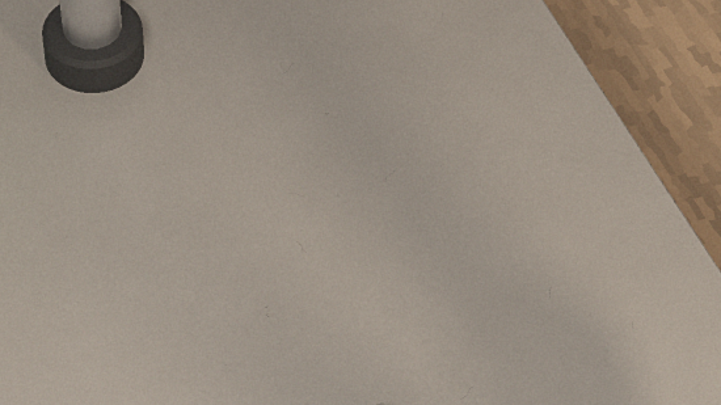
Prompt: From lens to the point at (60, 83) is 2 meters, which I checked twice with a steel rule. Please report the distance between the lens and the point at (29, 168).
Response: 1.95 meters

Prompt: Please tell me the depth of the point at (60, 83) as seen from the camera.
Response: 2 meters

